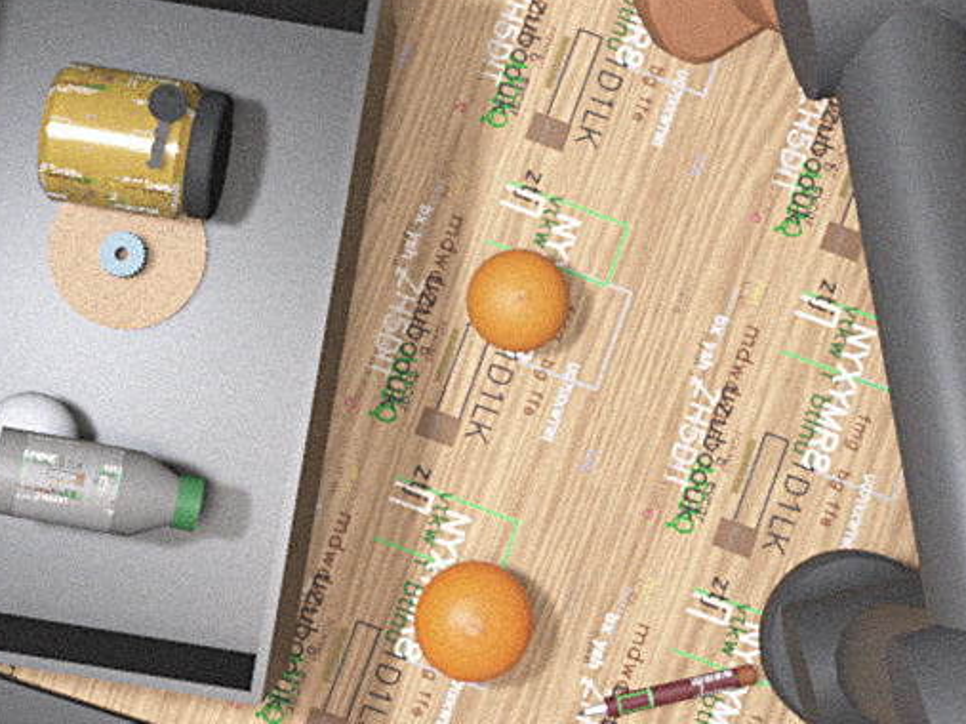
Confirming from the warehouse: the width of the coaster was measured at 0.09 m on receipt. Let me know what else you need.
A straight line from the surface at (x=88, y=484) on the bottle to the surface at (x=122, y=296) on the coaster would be 0.14 m long.
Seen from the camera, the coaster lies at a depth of 1.3 m.
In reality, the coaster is 0.09 m wide.
